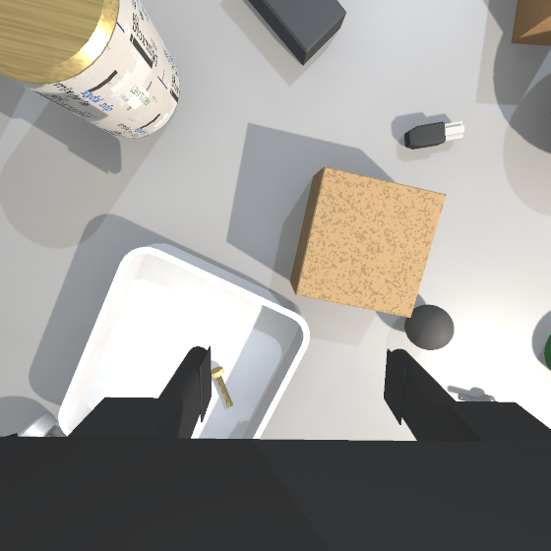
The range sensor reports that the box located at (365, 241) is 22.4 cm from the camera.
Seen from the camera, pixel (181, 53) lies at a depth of 24.7 cm.
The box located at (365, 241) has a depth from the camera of 22.4 cm.
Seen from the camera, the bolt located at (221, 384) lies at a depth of 28.2 cm.
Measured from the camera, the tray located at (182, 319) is 27.9 cm away.
